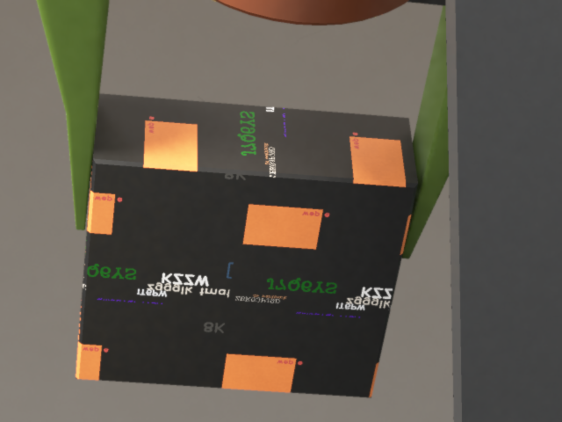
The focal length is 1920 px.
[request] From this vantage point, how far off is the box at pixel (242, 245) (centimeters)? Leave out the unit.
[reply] 47.9
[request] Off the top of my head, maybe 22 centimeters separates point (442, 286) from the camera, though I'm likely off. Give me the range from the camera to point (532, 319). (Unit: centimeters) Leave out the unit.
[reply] 34.5
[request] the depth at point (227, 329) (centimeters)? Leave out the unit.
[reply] 49.8
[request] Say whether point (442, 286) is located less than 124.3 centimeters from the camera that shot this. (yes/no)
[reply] yes
